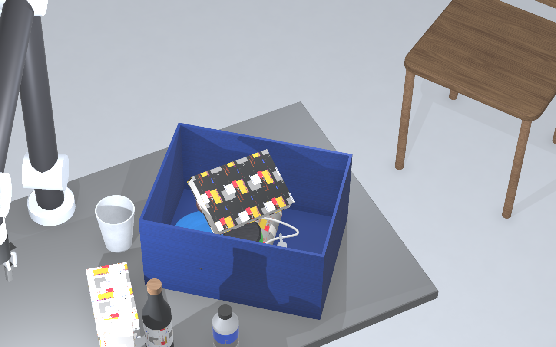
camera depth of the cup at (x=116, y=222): 3.04 meters.
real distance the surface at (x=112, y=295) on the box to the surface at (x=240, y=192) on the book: 0.35 meters.
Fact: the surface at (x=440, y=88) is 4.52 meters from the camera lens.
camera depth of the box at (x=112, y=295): 2.86 meters.
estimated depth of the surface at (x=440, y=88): 4.52 meters.
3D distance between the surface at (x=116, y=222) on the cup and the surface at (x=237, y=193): 0.34 meters.
